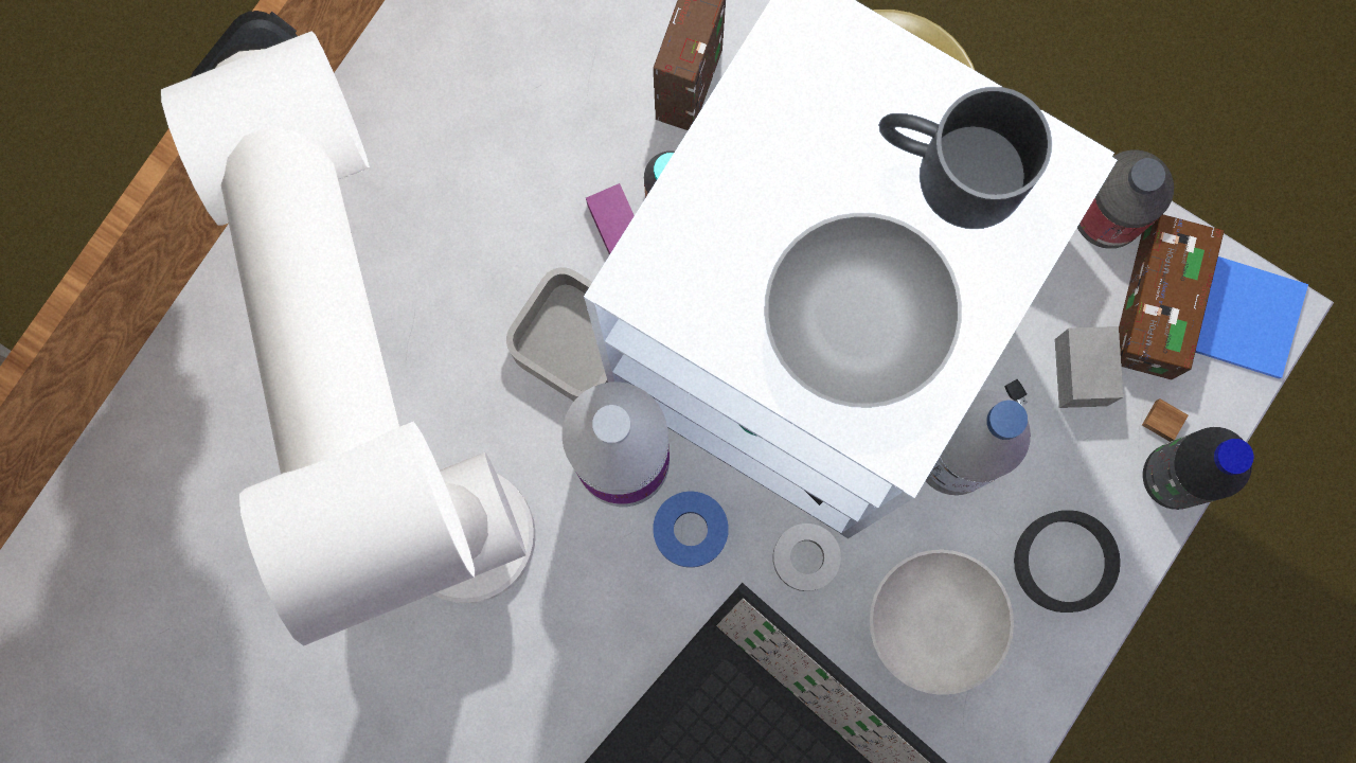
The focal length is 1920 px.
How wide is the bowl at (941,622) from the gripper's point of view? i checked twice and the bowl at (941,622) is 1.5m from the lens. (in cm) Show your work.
Distance from the camera = 150.0 cm (your figure)
Edges: (870, 622), (1013, 622)
Size in pixels = 1013 − 870 = 143 px
Physical size = distance from the camera × size in pixels ÷ focal length = 150.0 × 143 ÷ 1920 = 11.2 cm
